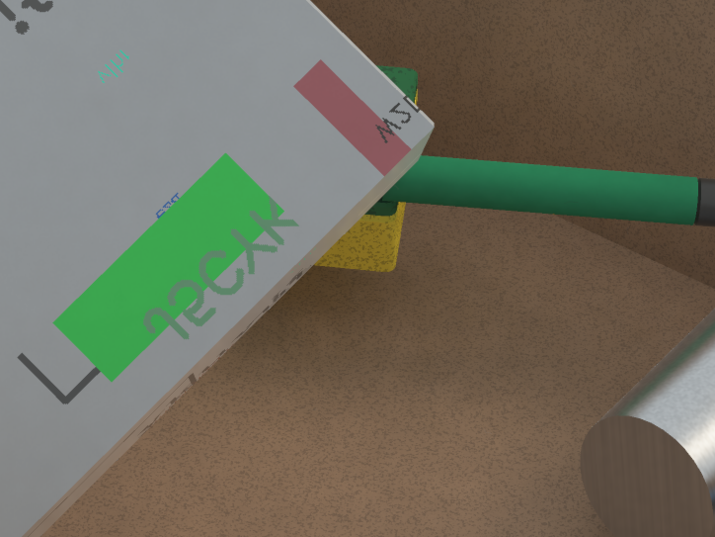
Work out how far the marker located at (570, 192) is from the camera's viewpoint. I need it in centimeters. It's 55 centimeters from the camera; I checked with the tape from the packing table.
No need to estimate: it's 55 centimeters.
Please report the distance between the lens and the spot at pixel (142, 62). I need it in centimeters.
44.2 centimeters.
